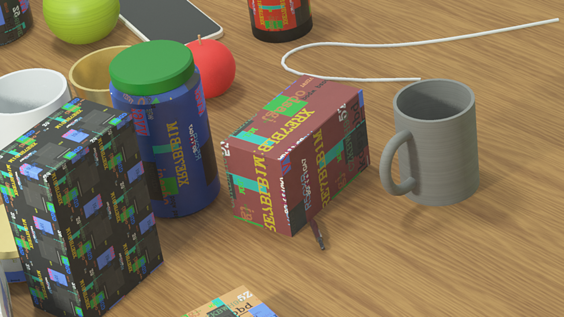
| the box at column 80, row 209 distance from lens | 1.09 m. |
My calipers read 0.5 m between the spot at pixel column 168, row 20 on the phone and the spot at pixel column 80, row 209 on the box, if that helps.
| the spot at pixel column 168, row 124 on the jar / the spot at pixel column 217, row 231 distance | 0.11 m. |
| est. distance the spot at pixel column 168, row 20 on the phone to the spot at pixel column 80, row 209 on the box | 0.5 m. |
